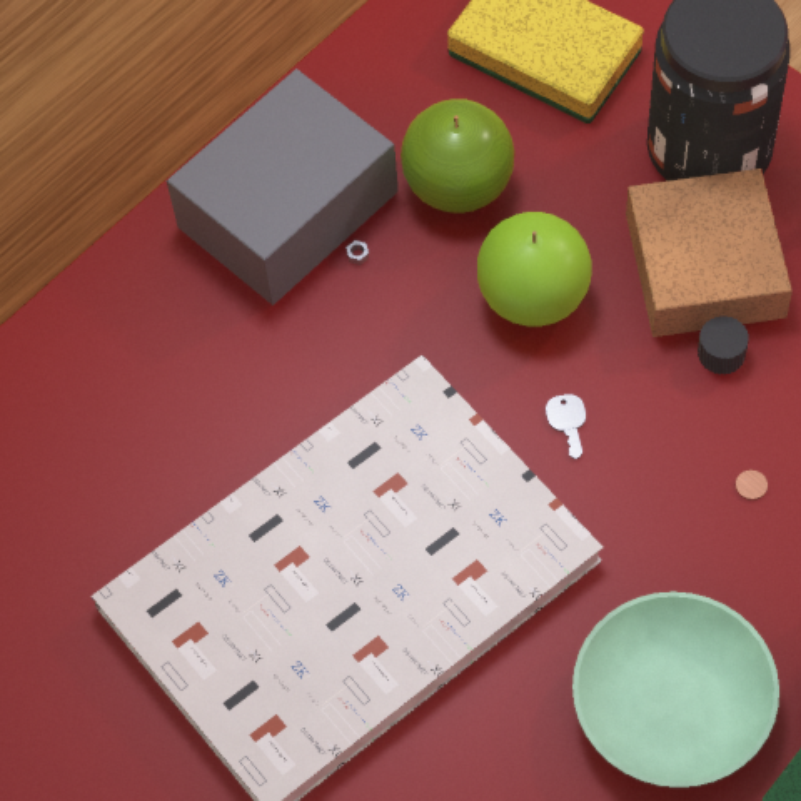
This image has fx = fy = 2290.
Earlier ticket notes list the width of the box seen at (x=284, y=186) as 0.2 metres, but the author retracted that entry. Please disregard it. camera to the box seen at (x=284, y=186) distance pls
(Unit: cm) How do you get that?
Physical size ≈ 12.8 cm
Edge pixels: (209, 253), (358, 117)
Size in pixels = √((358 - 209)² + (253 - 117)²) = 202 px
Depth = focal length × physical size / size in pixels = 2290 × 12.8 / 202 = 145.1 cm
